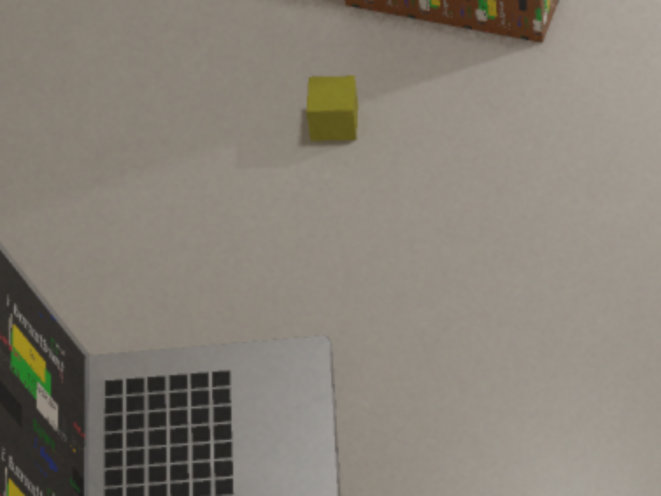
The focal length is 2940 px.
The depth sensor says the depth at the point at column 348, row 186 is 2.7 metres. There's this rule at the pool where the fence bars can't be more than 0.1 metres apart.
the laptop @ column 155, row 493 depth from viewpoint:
2.5 metres
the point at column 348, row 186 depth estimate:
2.7 metres
